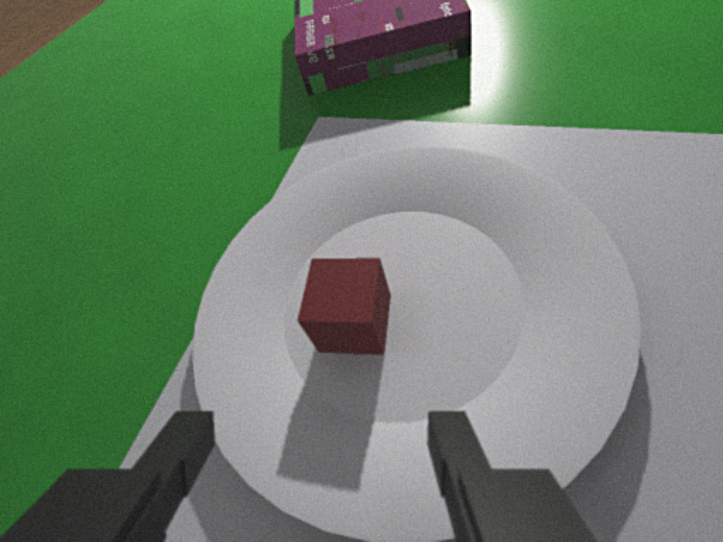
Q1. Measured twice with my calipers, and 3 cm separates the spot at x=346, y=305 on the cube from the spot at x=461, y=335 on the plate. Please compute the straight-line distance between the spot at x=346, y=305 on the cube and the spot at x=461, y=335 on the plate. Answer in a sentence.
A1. The straight-line distance between the spot at x=346, y=305 on the cube and the spot at x=461, y=335 on the plate is 3 cm.

